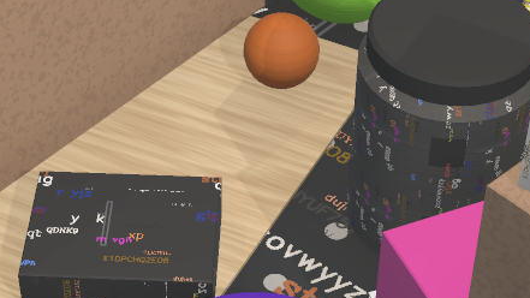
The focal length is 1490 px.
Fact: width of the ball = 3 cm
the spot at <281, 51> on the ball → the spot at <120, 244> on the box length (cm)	12
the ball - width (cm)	3
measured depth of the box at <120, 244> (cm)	53
